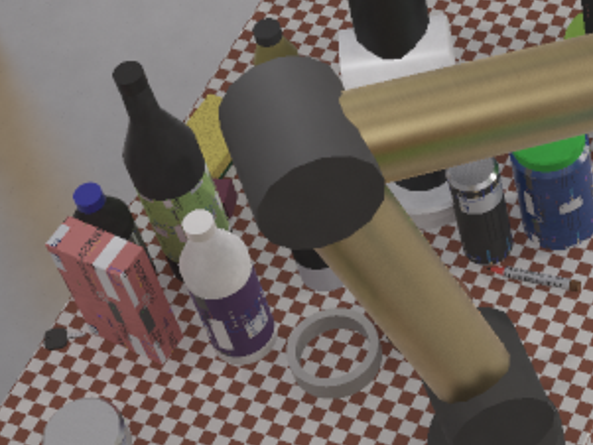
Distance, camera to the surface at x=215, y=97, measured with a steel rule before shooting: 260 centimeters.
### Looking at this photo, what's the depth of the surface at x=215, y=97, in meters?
2.6m.

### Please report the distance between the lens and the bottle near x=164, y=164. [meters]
2.27m.

